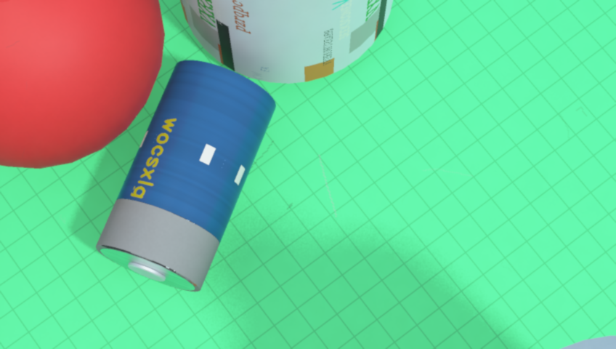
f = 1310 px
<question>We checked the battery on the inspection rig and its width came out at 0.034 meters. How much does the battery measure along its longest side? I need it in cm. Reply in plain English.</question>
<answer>The span of the battery along its longest direction is 6.8 centimeters.</answer>
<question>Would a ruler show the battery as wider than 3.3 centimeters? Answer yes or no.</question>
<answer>Yes</answer>
